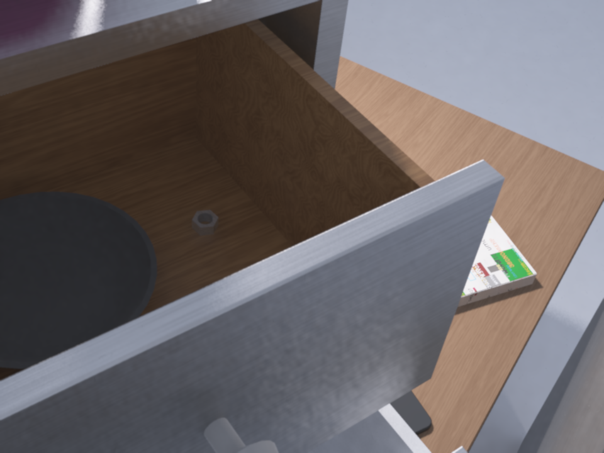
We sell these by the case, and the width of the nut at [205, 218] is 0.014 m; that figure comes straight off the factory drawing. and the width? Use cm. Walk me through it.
True span = 1.4 cm, as given
Answer: 1.4 cm
